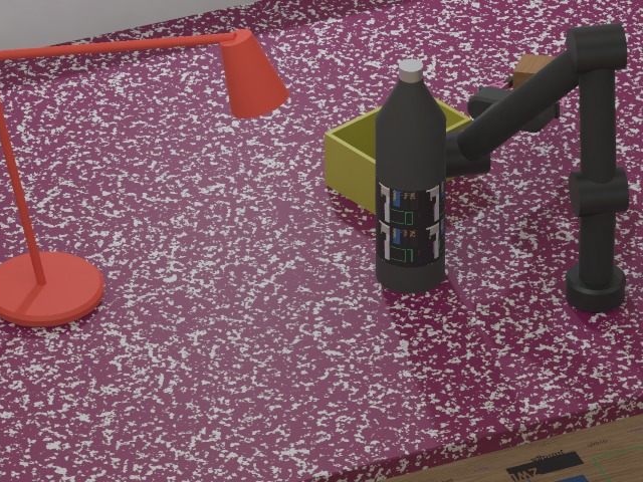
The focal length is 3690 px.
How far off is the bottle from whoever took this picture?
15ft
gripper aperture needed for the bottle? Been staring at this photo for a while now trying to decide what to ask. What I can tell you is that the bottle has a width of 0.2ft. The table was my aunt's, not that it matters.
0.2ft
